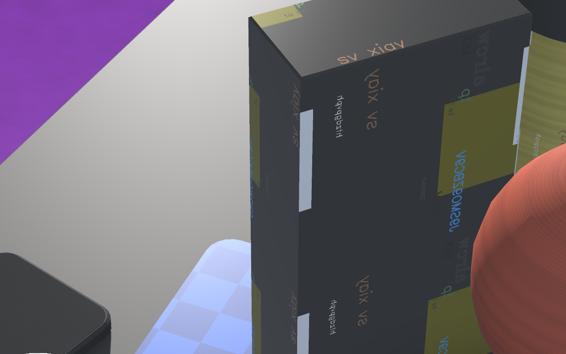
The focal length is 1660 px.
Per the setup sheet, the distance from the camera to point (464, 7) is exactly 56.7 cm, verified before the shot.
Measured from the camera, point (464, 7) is 56.7 cm away.
